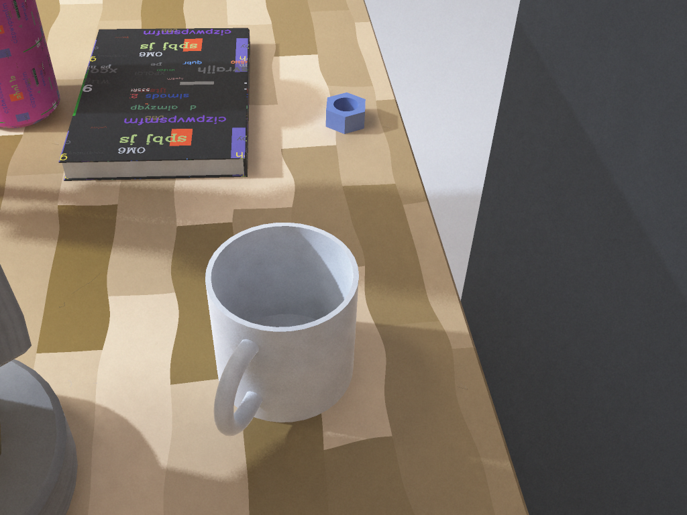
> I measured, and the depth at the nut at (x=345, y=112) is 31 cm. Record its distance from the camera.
31 cm
